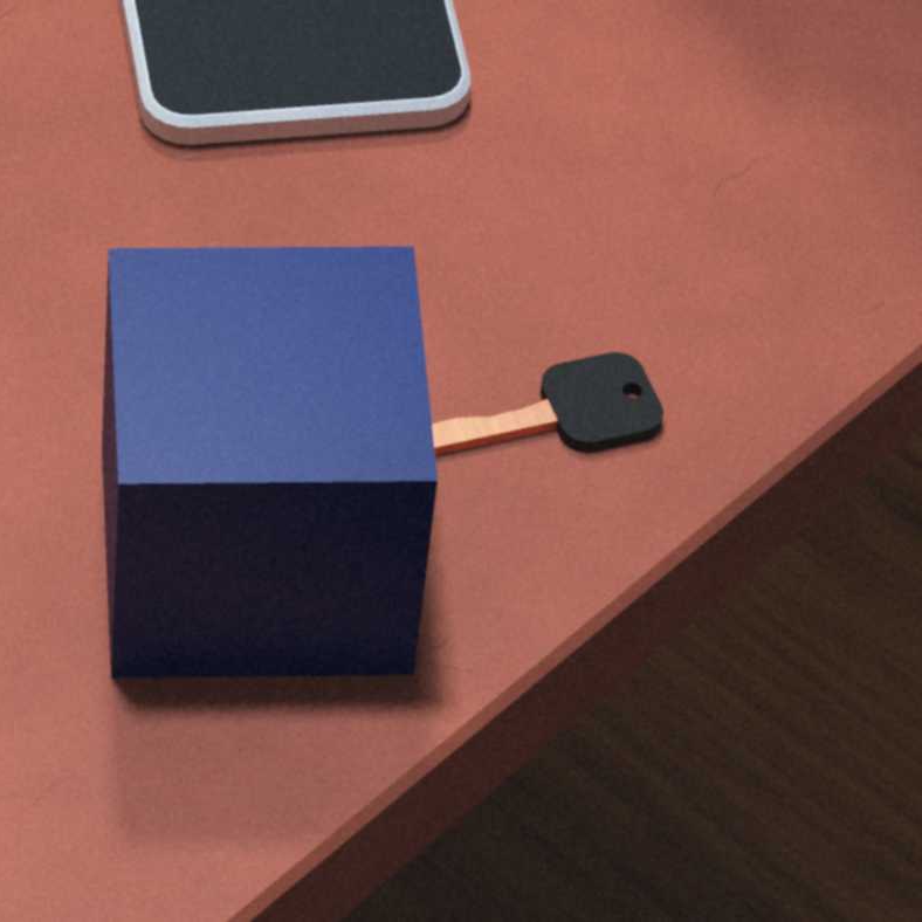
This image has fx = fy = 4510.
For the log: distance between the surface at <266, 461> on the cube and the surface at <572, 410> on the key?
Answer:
10.2 cm.
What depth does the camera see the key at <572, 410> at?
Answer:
88 cm.
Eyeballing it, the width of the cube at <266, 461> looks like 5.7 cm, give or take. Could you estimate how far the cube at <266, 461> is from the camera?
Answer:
80 cm.
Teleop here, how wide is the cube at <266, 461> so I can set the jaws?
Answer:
6.2 cm.
